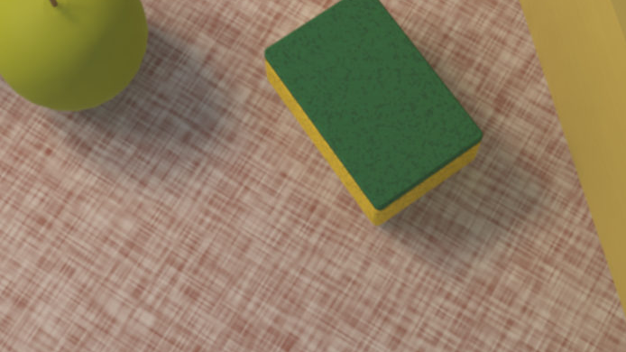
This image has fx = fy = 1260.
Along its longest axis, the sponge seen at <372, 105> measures 90mm.
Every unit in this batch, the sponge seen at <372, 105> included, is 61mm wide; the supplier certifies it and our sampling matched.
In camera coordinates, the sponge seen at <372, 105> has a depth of 536mm.
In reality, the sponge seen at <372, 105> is 61mm wide.
